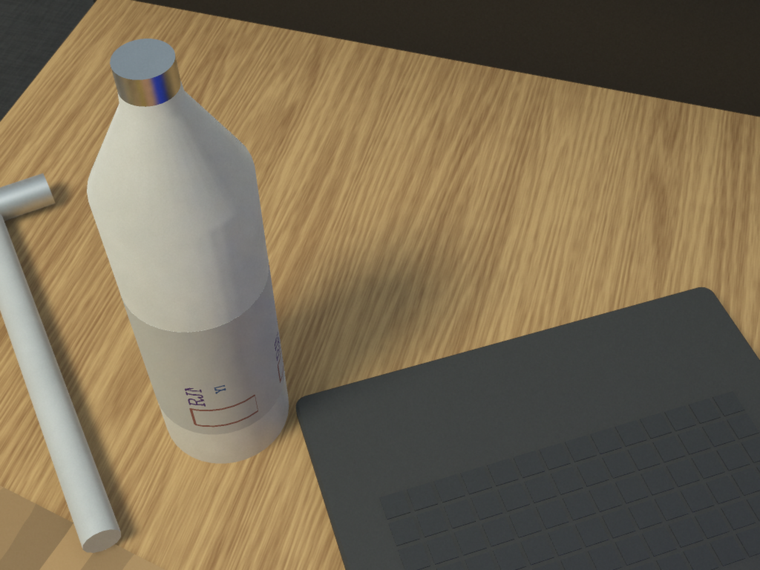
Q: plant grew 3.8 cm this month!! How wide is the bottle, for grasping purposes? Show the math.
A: Distance ~ 52.8 cm
Endpoints: (114, 275), (262, 224)
Apparent span = sqrt((262 - 114)**2 + (275 - 224)**2) = 157 px
Focal length ~ 970 px
Actual span = distance * apparent span / focal length = 52.8 * 157 / 970 = 8.5 cm
